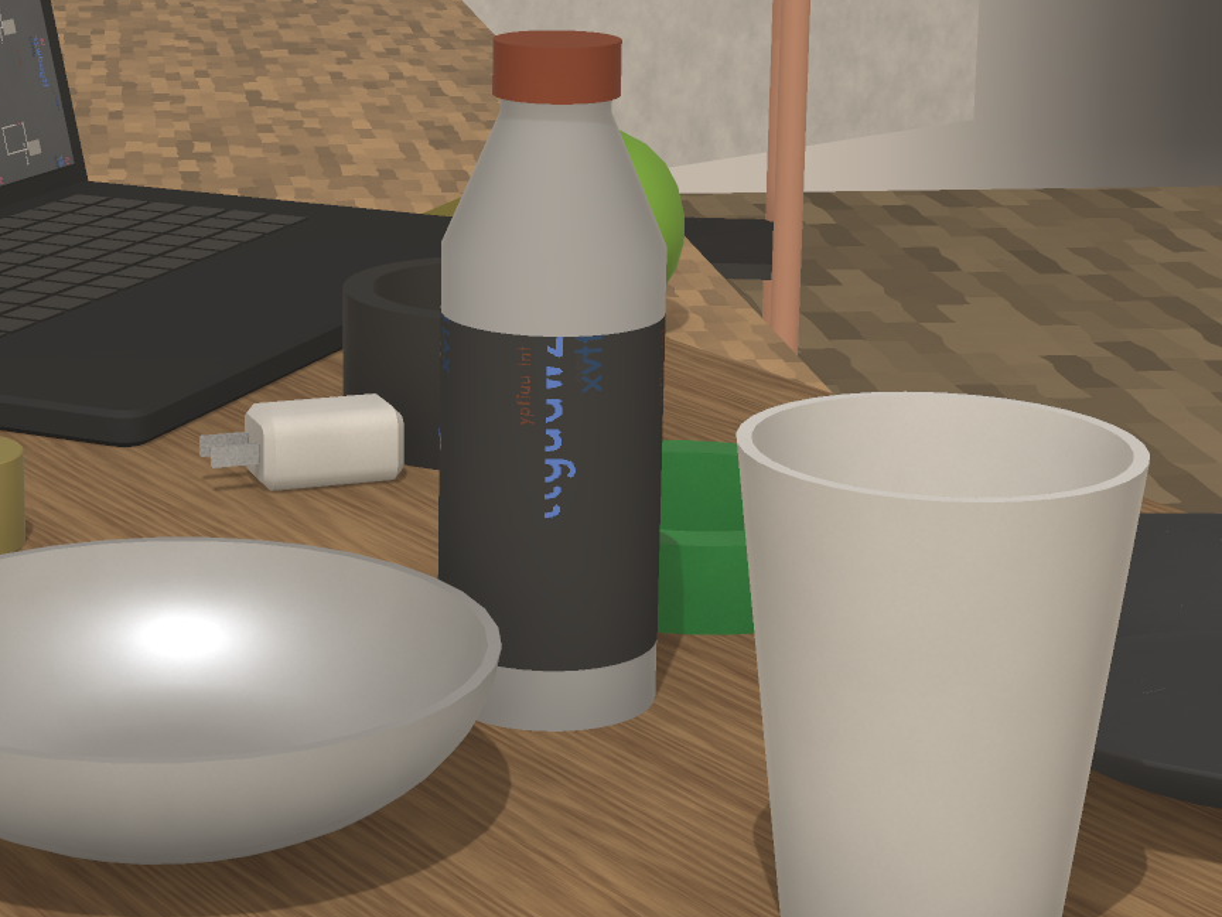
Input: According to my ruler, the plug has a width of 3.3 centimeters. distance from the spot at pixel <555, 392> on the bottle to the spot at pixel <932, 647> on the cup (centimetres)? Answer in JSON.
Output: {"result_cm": 18.9}
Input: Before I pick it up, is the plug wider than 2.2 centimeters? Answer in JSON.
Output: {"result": true}
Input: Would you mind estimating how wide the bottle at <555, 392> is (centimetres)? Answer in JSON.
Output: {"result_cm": 6.4}
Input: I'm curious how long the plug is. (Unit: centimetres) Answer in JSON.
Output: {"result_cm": 7.7}
